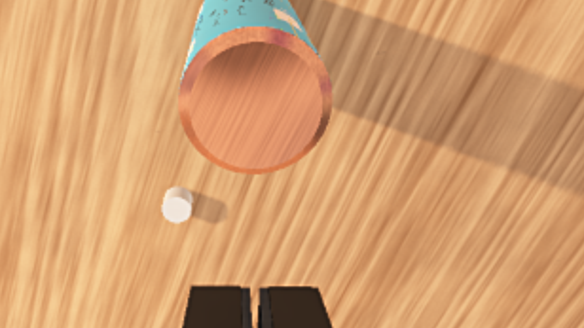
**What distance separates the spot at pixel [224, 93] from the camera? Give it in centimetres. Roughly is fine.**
approximately 19 cm

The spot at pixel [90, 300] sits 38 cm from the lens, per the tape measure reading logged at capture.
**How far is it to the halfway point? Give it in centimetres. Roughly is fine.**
19 cm

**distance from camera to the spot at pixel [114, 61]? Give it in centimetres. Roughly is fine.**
approximately 32 cm

